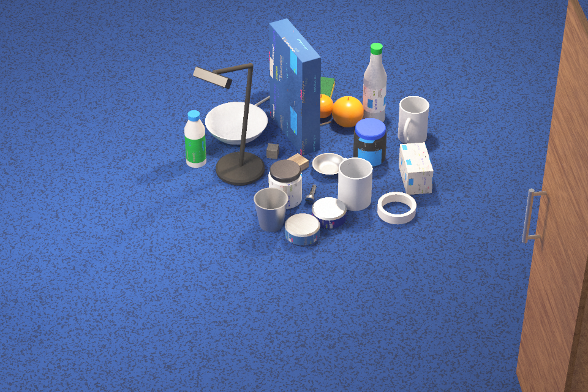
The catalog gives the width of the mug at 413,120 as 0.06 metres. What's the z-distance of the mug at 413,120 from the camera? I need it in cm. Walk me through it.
True size ≈ 6.0 cm (your figure)
Edges: (398, 119), (428, 121)
Size in pixels = √((428 - 398)² + (121 - 119)²) = 30 px
Focal length ≈ 1490 px
Distance from the camera = focal length · true size / size in pixels = 1490 · 6.0 / 30 = 298.0 cm
